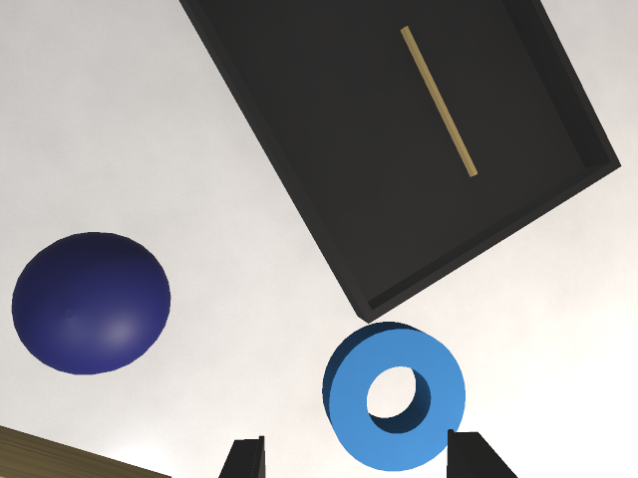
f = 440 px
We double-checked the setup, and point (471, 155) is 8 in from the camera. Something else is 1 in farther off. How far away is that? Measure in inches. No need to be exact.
9 in

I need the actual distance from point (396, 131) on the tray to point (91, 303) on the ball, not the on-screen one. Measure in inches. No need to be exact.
Roughly 5 in

